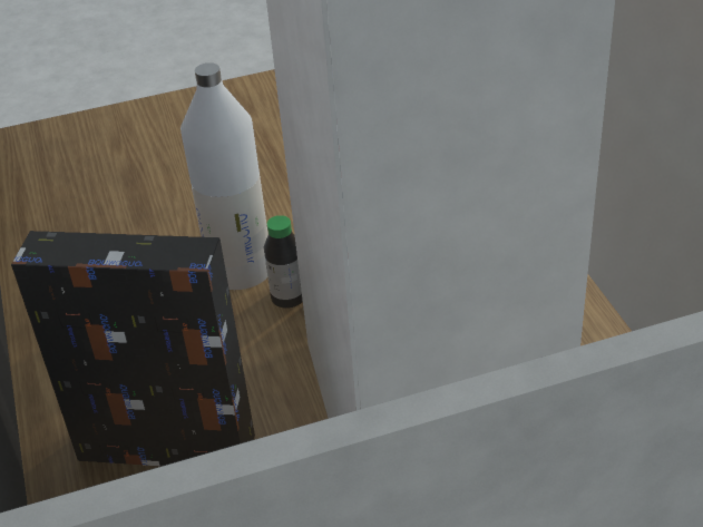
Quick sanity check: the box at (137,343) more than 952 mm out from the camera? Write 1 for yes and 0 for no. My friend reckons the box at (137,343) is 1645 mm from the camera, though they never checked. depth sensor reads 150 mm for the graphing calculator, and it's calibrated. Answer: 1.
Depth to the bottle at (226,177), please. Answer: 1365 mm.
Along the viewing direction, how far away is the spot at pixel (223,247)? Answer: 1437 mm.
